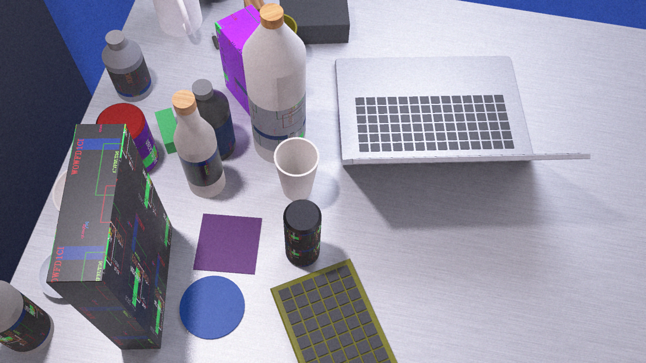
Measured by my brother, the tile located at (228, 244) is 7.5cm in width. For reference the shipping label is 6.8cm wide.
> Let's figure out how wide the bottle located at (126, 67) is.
4.9cm.
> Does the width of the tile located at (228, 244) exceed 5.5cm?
Yes.
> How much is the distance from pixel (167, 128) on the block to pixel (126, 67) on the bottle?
9.2cm.
